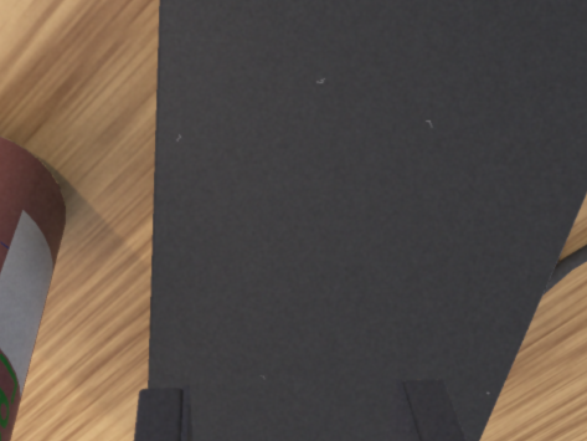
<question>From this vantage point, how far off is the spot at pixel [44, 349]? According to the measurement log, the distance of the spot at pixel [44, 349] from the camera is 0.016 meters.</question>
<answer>That 0.016 meters doesn't fit this picture. I'd estimate 0.304 meters.</answer>
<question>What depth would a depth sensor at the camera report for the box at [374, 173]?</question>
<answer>Approximately 0.198 meters</answer>
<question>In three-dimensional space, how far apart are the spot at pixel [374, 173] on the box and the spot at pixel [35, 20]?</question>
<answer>Approximately 0.121 meters</answer>
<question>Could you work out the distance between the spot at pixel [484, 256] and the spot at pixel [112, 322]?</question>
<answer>Approximately 0.162 meters</answer>
